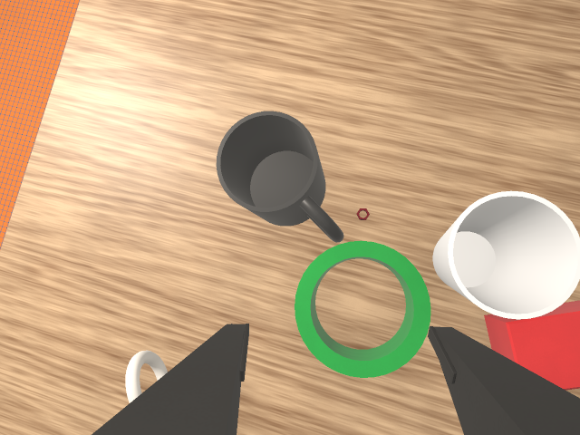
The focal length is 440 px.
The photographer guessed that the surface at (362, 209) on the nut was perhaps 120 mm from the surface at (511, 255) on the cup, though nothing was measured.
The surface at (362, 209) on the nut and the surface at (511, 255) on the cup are 119 mm apart.
